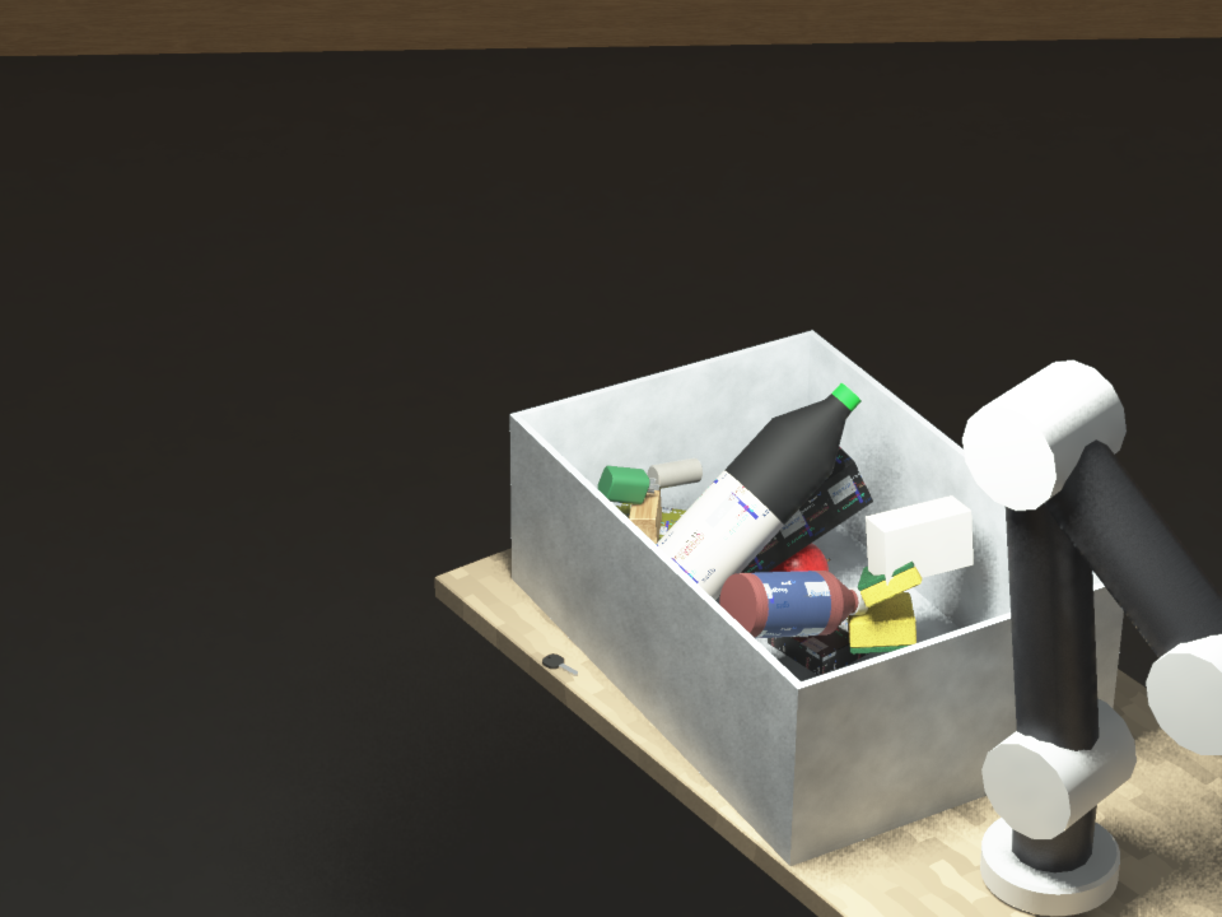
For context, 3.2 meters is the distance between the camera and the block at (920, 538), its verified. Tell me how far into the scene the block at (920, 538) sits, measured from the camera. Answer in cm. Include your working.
Depth ≈ 320.0 cm (your figure)
Answer: 320.0 cm
